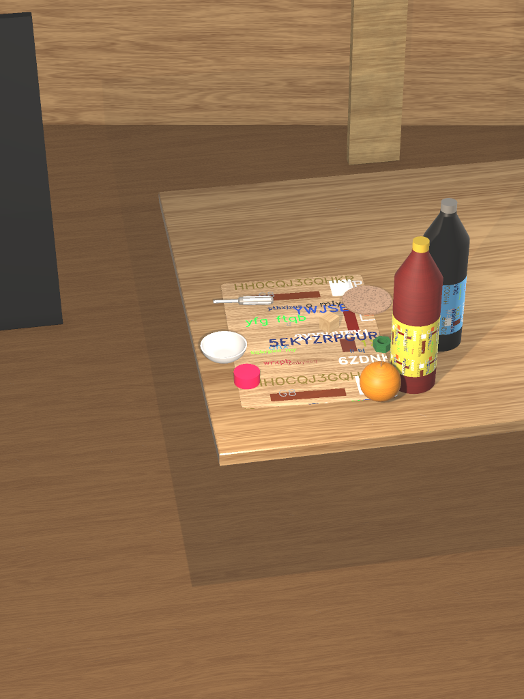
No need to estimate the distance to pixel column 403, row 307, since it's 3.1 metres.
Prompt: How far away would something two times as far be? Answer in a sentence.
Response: Going by the figure you gave, it's 6.2 metres.

